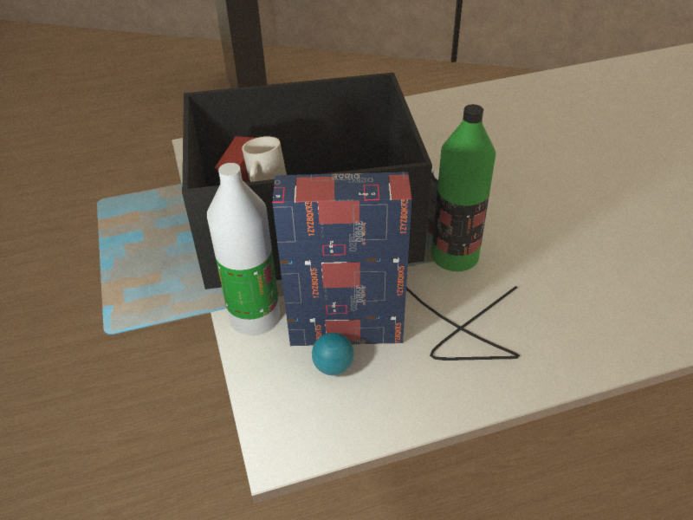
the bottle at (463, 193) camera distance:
111.8cm
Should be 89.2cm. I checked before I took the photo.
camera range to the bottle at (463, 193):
89.2cm
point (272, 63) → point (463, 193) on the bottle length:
205.4cm
